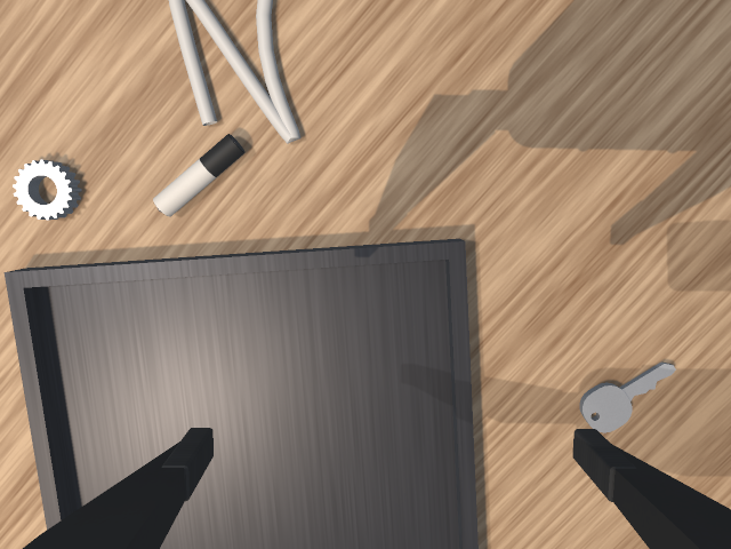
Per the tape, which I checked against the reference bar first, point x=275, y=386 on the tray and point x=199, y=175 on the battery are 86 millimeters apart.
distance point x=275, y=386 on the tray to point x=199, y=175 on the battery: 86 millimeters
